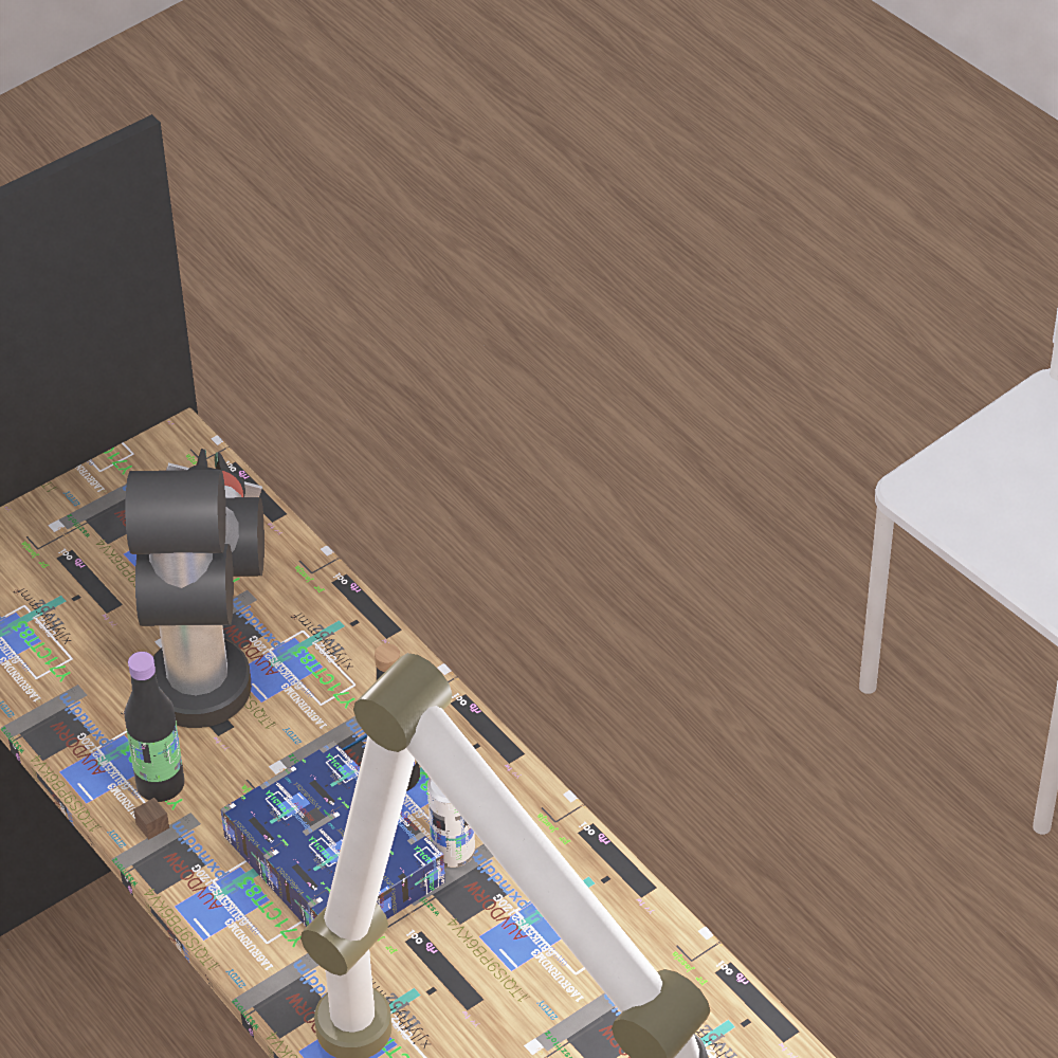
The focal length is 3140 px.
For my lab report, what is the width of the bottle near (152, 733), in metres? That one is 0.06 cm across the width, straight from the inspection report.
About 0.06 m, going by the photo. Is 0.06 cm a typo?
